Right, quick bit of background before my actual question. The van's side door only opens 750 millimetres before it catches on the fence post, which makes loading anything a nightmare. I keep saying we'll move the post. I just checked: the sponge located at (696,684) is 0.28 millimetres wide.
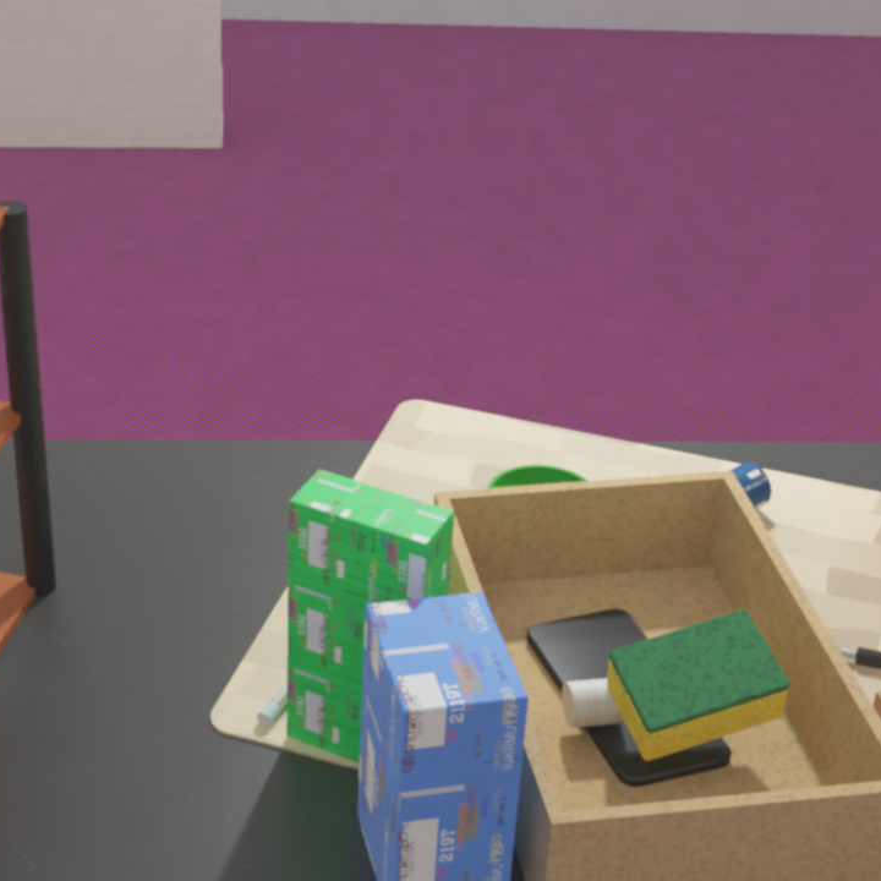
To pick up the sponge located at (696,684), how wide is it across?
It looks closer to 65 millimetres, so I'd double-check that 0.28 millimetres.
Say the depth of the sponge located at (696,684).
1049 millimetres
